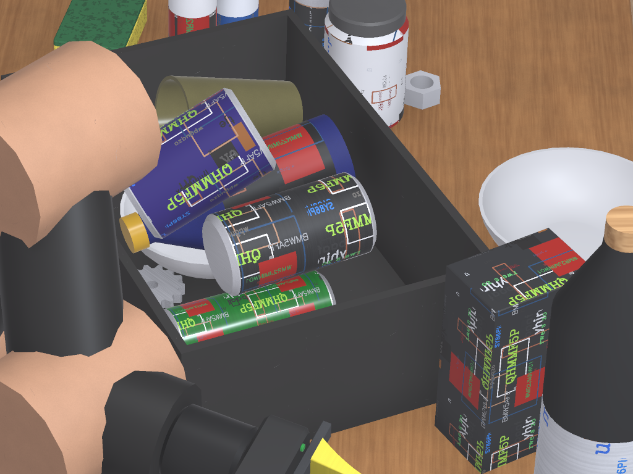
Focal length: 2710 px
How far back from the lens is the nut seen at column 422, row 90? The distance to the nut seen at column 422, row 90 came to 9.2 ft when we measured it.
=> From what you told me, 9.2 ft.
